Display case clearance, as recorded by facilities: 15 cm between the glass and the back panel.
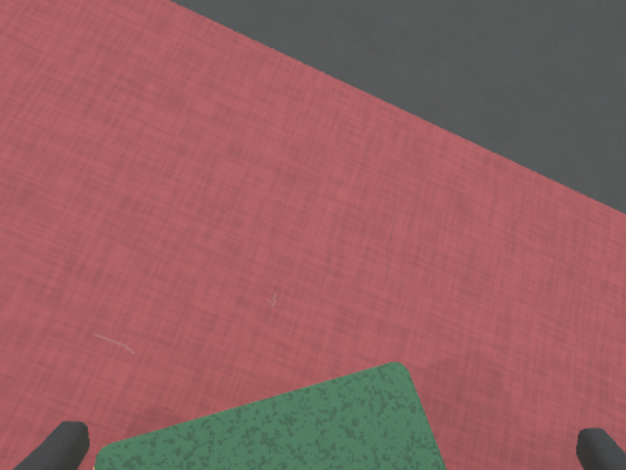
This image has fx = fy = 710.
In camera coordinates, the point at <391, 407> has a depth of 14 cm.
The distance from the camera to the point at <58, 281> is 16.6 cm.
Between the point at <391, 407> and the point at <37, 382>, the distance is 7.7 cm.
